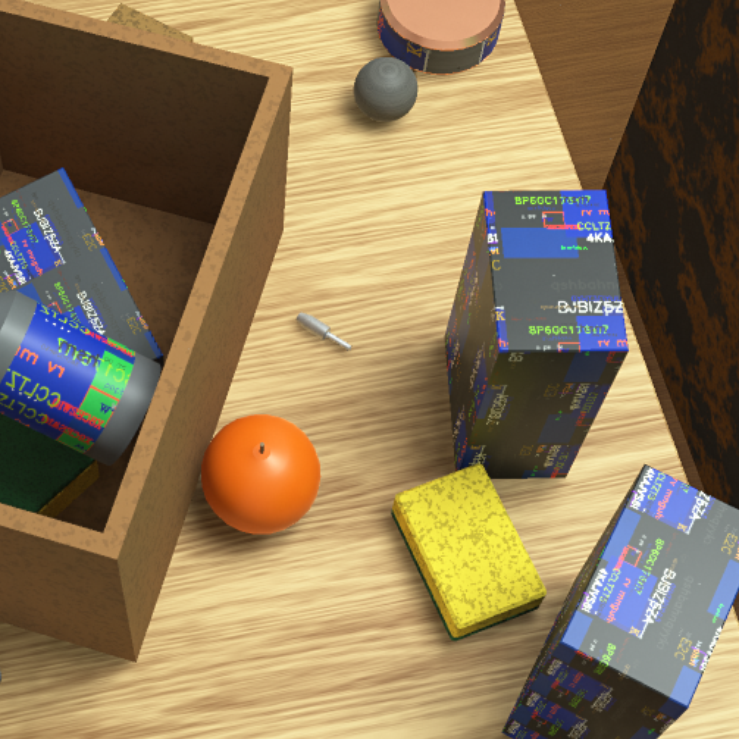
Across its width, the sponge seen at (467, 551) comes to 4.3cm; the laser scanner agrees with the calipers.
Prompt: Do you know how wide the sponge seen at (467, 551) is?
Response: 4.3cm.

